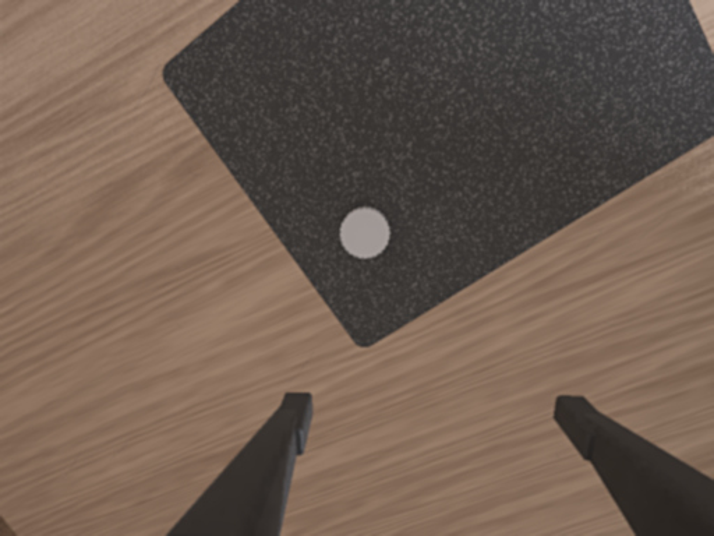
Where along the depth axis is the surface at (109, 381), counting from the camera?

0.254 meters.

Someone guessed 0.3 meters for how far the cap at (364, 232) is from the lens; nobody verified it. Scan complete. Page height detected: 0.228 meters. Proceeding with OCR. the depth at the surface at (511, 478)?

0.258 meters.

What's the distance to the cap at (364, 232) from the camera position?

0.204 meters.

